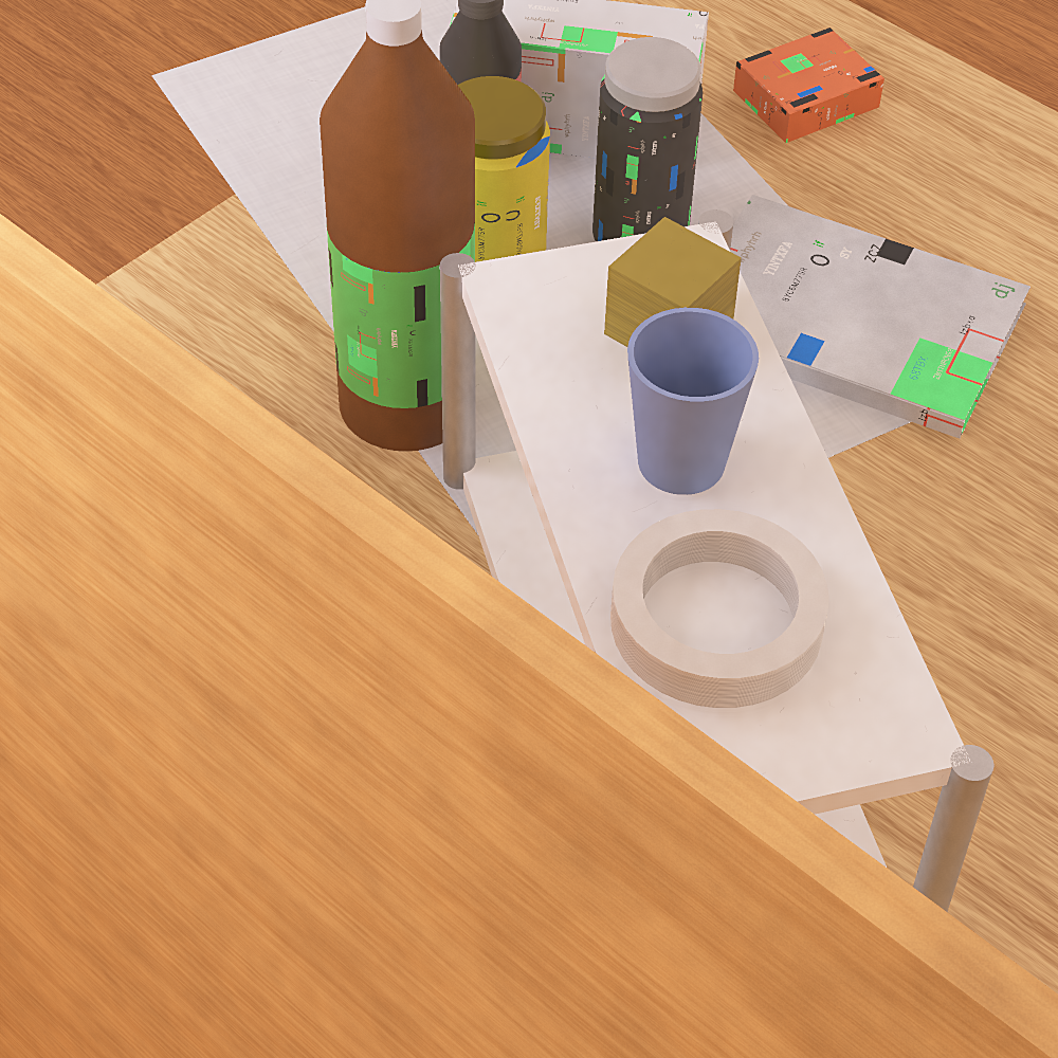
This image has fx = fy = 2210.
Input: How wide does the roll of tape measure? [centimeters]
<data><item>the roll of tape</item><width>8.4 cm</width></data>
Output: 8.4 cm
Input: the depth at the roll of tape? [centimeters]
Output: About 84.4 cm
